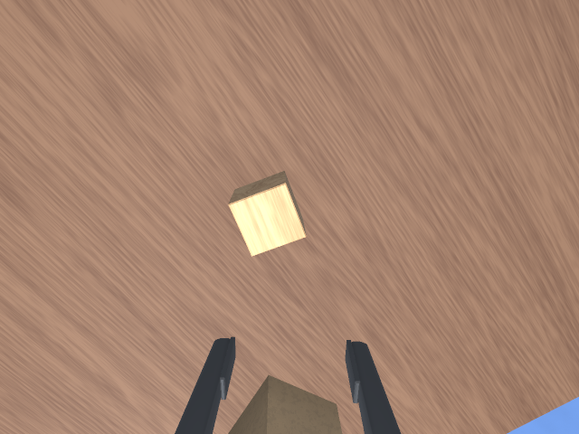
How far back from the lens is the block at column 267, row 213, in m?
0.213 m.
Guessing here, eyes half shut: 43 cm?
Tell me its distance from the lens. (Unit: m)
0.213 m.
